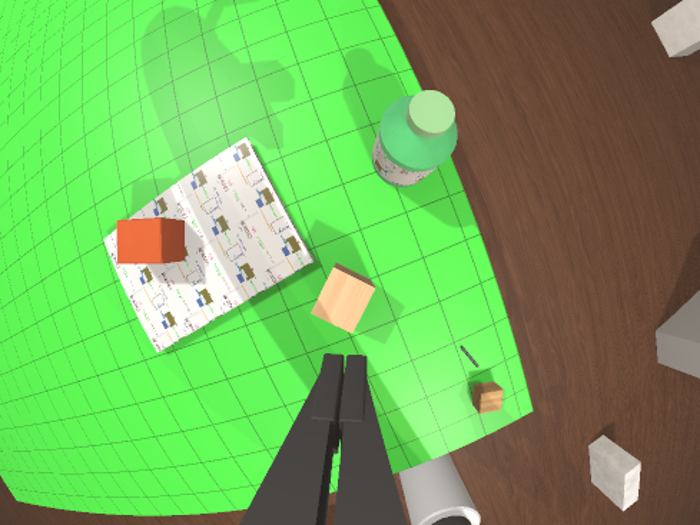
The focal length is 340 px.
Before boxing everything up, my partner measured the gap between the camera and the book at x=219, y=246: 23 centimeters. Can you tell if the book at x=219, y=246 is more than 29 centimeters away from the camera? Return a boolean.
False

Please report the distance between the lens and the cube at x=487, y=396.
23 centimeters

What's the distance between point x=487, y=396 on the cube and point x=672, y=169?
118 centimeters

